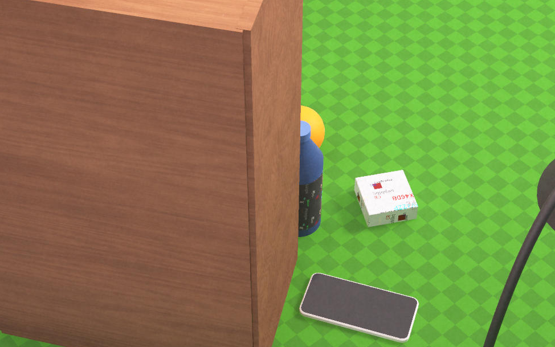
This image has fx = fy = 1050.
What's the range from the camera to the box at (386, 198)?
I'd estimate 1554 millimetres.
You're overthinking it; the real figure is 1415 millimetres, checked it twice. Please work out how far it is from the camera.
That's given as 1415 millimetres.
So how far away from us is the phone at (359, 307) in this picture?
1318 millimetres from the camera.
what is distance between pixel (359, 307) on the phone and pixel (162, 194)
Straight line: 395 millimetres.
